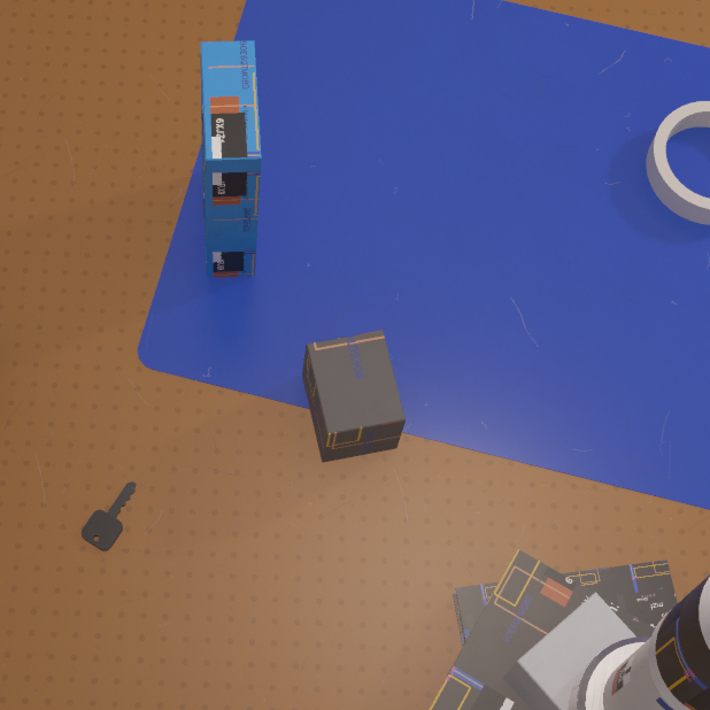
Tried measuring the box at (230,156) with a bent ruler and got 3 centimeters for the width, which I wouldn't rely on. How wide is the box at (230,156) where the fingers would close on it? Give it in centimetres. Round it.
4
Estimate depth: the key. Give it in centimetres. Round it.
113
